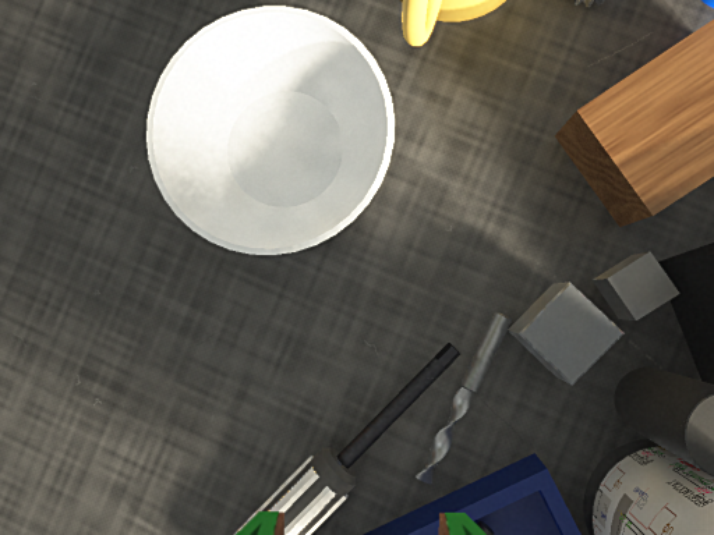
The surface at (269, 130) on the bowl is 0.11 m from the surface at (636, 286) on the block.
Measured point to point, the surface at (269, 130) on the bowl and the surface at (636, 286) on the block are 0.11 m apart.
